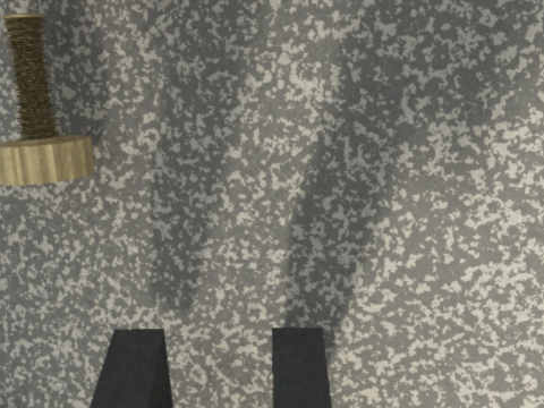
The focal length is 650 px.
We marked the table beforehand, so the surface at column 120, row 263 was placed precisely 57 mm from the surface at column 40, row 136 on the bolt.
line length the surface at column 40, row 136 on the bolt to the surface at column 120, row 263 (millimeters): 57
